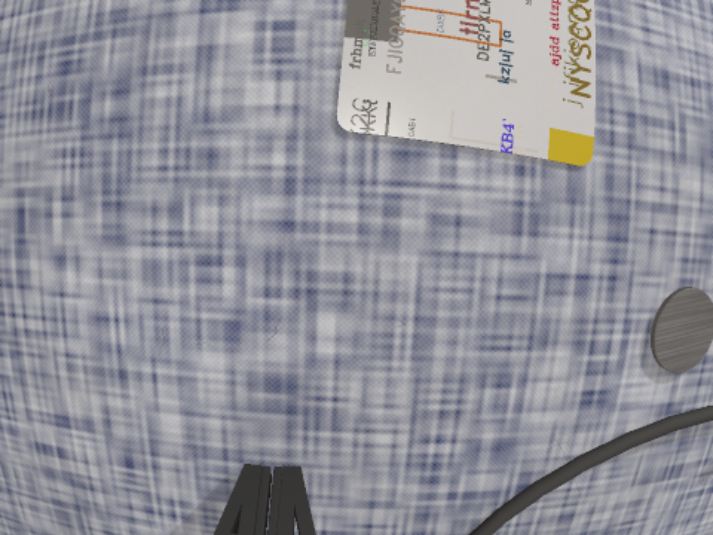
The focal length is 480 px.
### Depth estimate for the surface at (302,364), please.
9.5 centimeters

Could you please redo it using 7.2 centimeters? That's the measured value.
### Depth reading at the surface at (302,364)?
7.2 centimeters

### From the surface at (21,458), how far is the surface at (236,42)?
8.9 centimeters

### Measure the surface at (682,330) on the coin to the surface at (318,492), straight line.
7.1 centimeters

